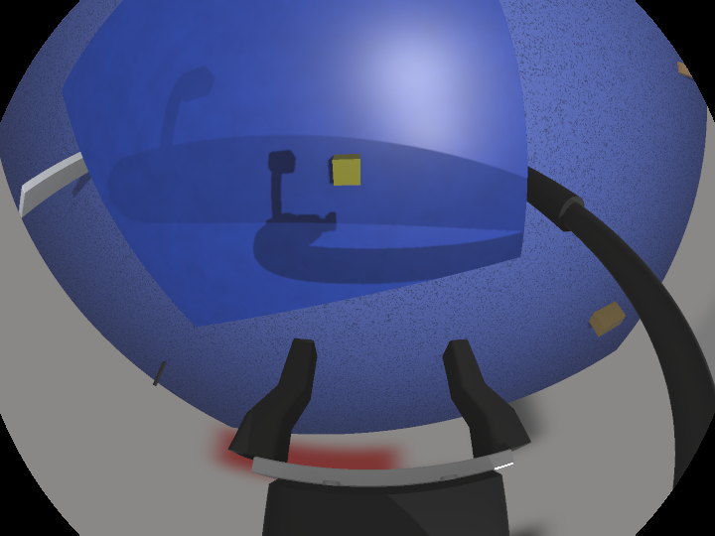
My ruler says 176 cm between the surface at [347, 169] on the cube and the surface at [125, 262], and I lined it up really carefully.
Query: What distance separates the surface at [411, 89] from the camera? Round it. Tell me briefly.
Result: 23 cm from the camera.
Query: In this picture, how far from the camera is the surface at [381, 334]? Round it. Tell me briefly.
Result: It's 145 cm away.
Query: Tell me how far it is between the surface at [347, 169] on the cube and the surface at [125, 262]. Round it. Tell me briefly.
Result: That's given as 176 cm.
